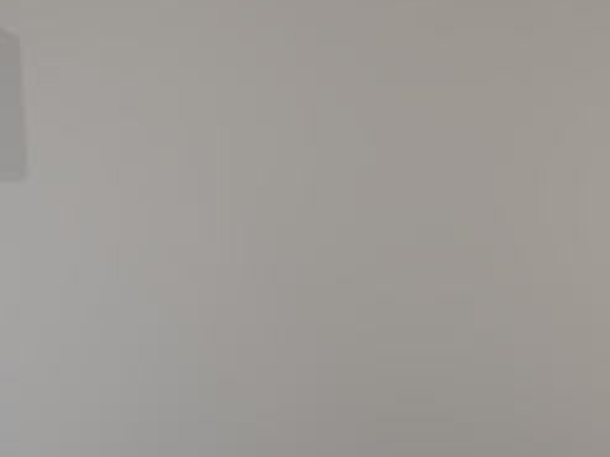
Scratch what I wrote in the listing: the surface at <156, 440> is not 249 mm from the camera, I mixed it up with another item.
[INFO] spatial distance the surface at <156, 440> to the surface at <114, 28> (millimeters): 71
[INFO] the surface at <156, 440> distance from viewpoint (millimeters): 207
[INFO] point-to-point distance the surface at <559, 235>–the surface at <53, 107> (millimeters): 84
